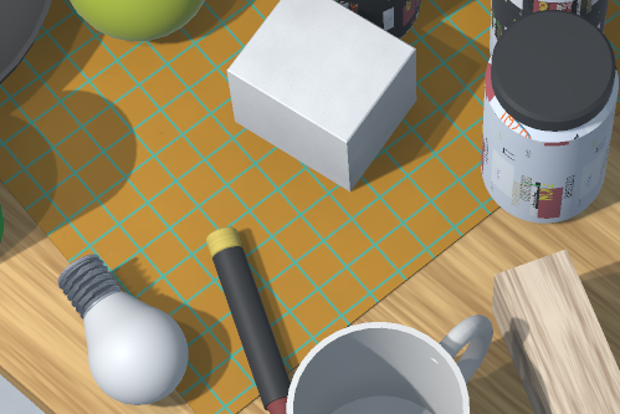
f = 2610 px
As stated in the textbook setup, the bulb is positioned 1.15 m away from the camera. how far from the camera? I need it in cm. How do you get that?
Distance = 115.0 cm, as given
So the depth is 115.0 cm.
